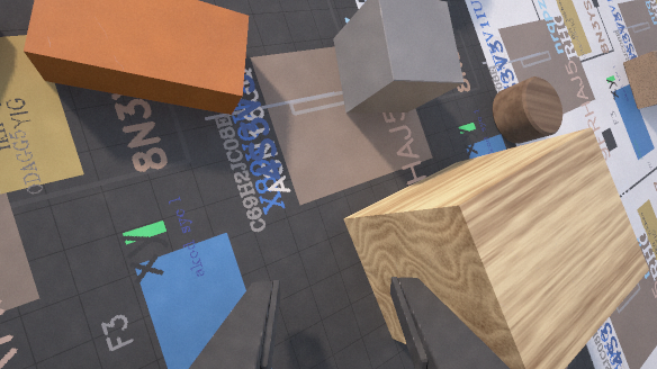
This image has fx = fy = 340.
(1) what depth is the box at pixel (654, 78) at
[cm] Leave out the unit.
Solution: 31
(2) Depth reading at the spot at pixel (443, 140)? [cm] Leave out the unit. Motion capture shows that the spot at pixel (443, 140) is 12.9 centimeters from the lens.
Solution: 12.9
